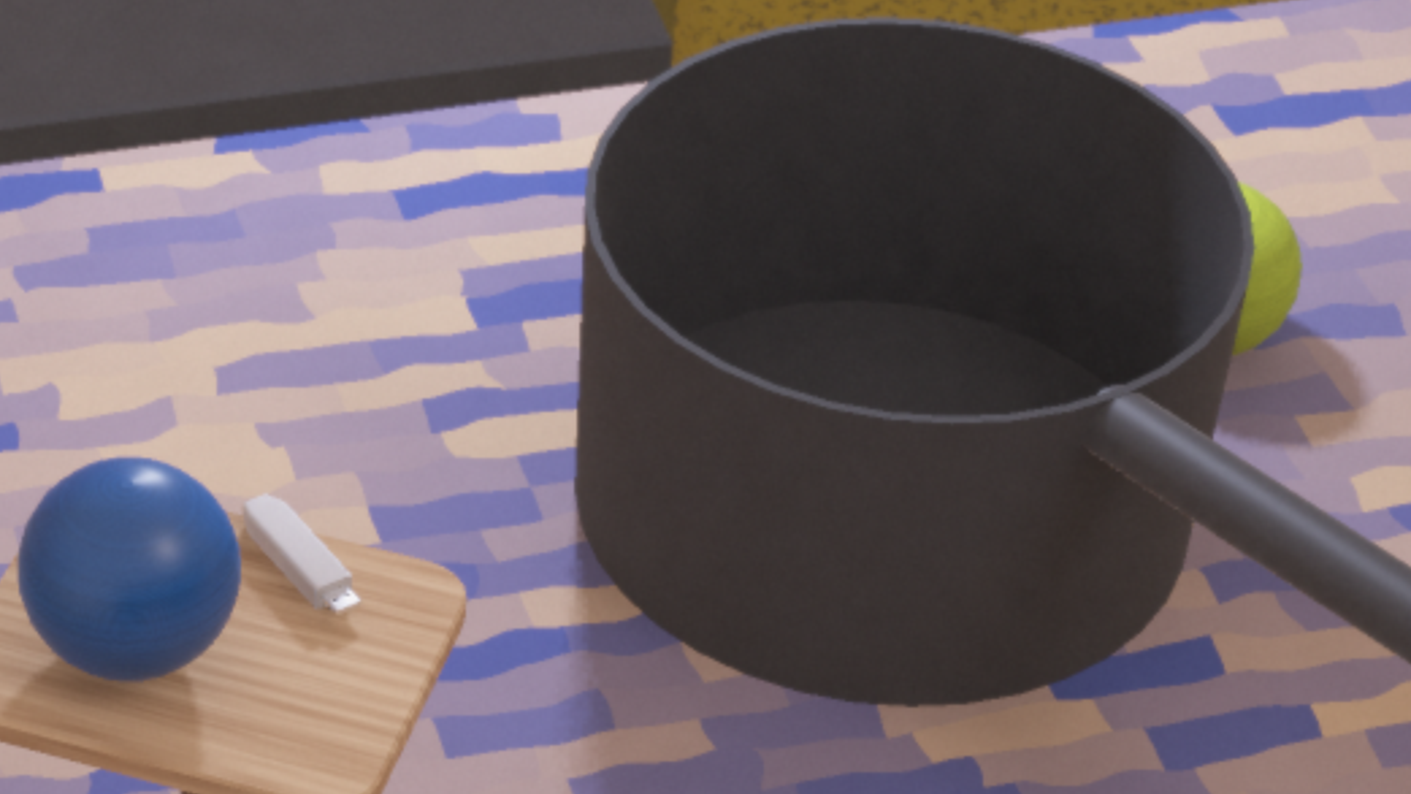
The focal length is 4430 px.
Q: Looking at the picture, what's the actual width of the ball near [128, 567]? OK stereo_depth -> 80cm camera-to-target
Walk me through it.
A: Distance ~ 80.0 cm (from the question)
Edge pixels: (28, 518), (229, 618)
Span in the image = sqrt((229 - 28)**2 + (618 - 518)**2) = 225 px
Physical span = distance * span in the image / focal length = 80.0 * 225 / 4430 = 4.1 cm
